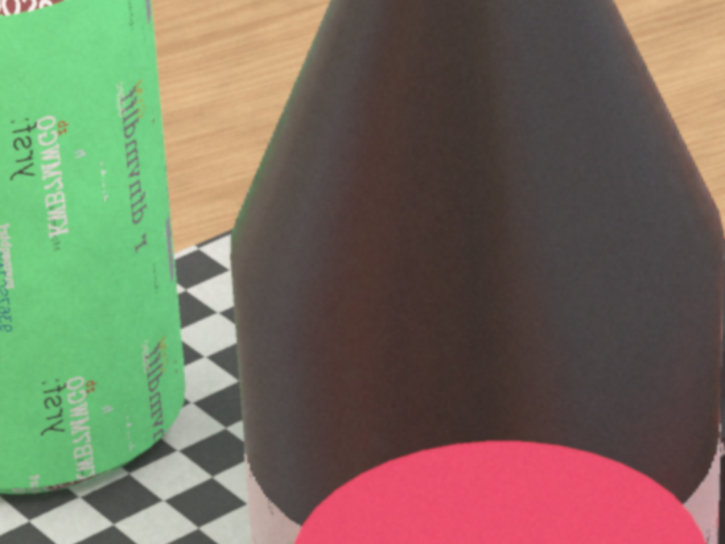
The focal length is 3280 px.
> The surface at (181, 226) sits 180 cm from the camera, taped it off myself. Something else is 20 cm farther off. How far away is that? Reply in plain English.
It works out to 200 cm.
